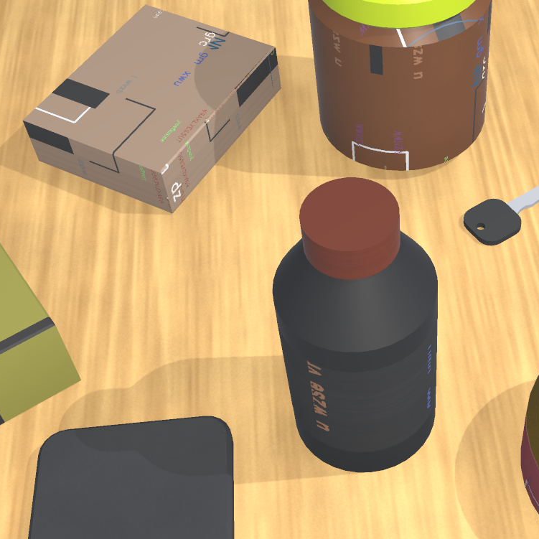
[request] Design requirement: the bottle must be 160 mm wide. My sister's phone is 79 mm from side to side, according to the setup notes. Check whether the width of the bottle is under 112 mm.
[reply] Yes.
